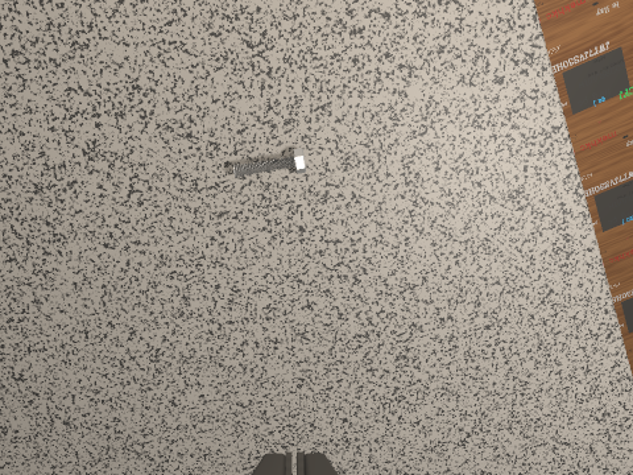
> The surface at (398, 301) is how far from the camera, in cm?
32.6 cm
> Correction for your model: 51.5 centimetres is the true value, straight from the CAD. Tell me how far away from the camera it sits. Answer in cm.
51.5 cm
